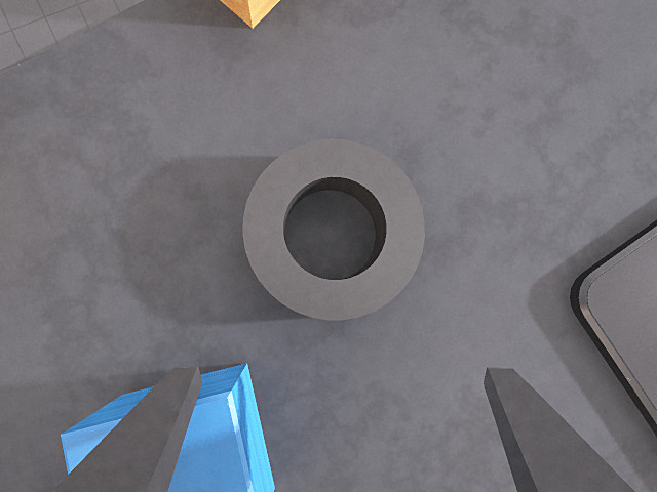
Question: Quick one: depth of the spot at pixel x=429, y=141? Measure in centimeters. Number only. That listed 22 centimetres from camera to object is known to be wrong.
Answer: 16.1

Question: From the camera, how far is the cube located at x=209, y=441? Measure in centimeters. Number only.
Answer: 10.7

